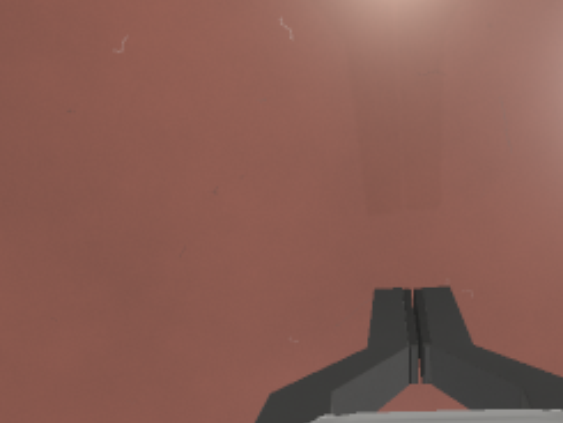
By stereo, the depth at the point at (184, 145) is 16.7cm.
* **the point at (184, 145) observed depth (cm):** 16.7
